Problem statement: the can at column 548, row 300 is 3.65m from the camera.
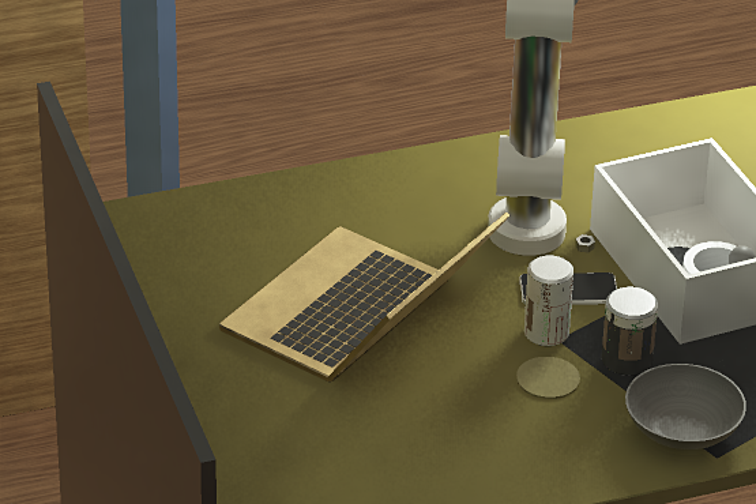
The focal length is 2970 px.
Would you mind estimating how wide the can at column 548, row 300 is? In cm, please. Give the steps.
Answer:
Depth = 365.0 cm (your figure)
Edges: (525, 299), (570, 302)
Apparent size = sqrt((570 - 525)**2 + (302 - 299)**2) = 45 px
Physical size = depth * apparent size / focal length = 365.0 * 45 / 2970 = 5.5 cm
